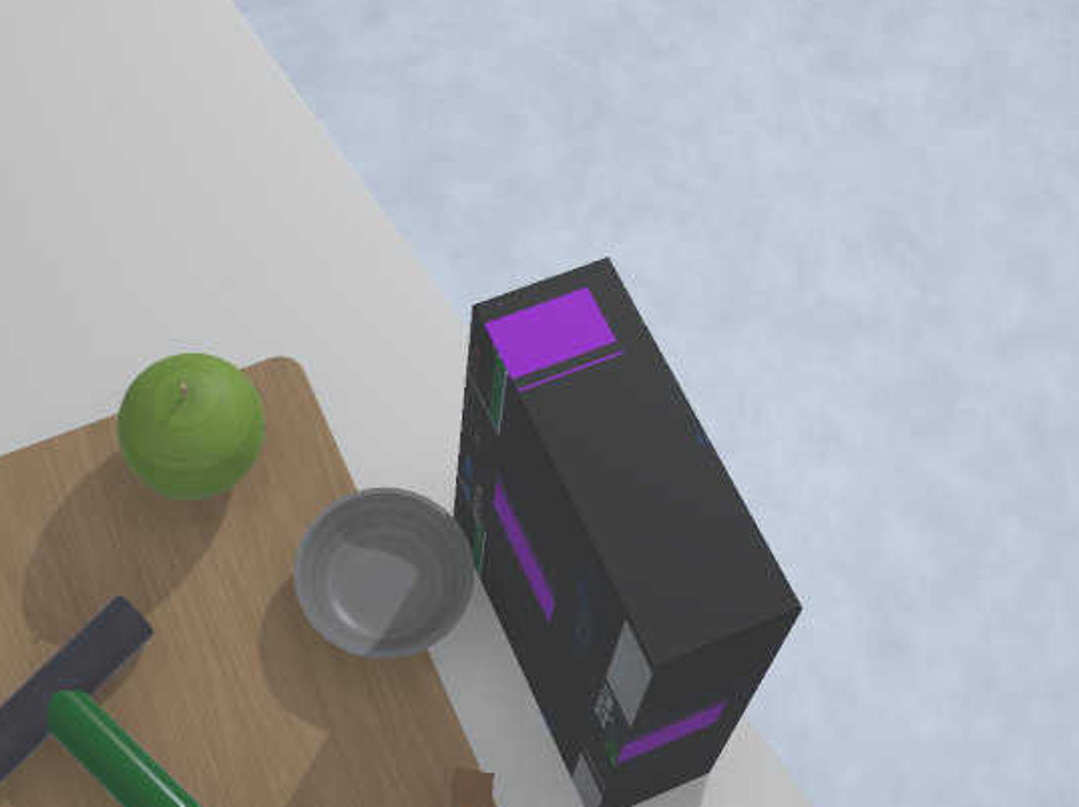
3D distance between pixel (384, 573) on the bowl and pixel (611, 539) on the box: 24.6 cm
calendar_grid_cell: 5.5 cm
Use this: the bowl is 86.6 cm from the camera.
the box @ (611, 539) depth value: 65.5 cm
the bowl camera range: 86.6 cm
